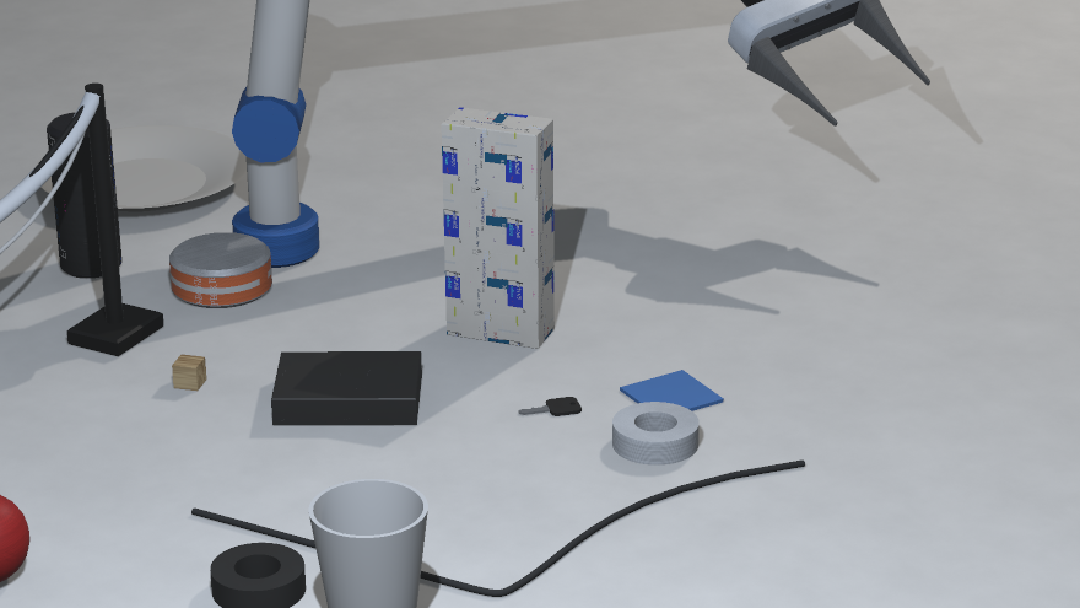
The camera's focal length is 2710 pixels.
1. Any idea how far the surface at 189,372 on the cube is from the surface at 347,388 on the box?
Approximately 13 cm.
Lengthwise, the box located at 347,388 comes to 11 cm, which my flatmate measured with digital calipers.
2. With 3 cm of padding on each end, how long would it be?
Going by the figure you gave, it's 17 cm.
